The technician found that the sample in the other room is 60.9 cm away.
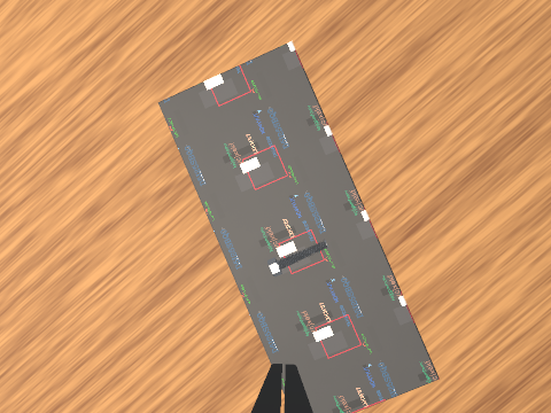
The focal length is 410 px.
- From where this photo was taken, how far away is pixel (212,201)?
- Looks like 24.6 cm.
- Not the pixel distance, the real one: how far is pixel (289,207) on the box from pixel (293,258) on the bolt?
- My estimate is 3.1 cm.
